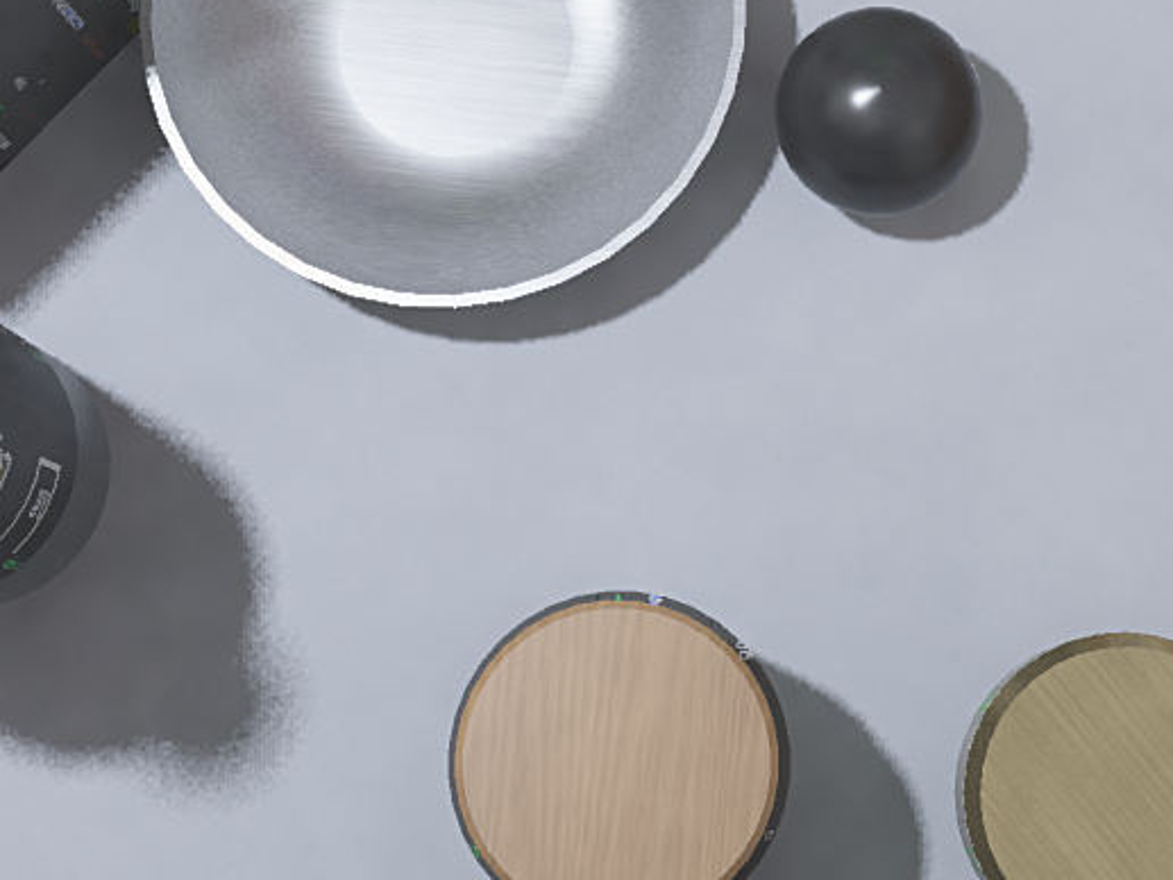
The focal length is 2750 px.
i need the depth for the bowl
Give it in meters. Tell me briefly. The bowl sits about 0.773 m away.
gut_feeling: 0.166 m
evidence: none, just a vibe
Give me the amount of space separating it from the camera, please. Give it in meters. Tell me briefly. Somewhere near 0.773 m.
